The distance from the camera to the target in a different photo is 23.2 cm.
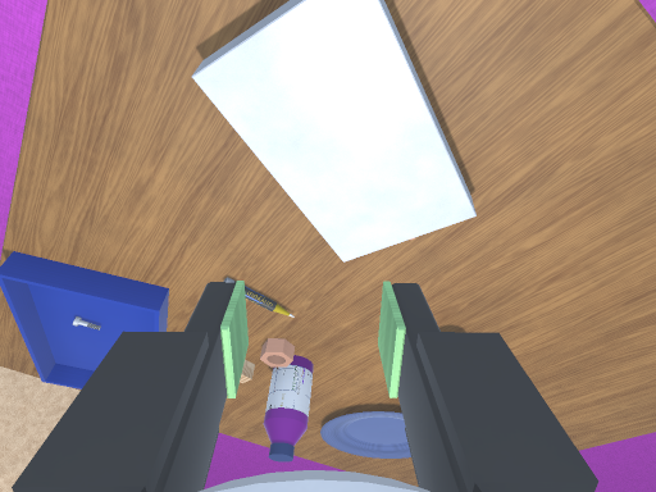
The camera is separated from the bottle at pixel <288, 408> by 51 cm.
